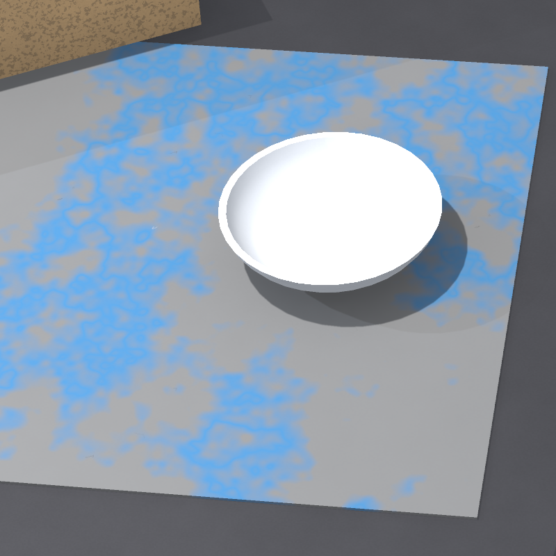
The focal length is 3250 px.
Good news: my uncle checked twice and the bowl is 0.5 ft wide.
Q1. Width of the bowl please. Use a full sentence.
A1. The width across the bowl works out to 0.5 ft.

